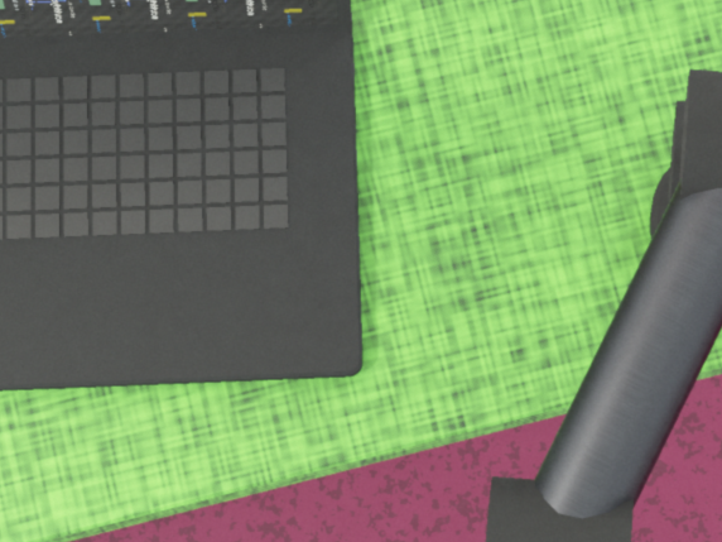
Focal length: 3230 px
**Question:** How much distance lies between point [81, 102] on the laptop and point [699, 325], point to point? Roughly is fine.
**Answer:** Roughly 0.6 metres

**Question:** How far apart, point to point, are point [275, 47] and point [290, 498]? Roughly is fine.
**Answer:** Roughly 0.7 metres

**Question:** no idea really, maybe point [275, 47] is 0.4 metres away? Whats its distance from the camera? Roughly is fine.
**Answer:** Roughly 2.2 metres

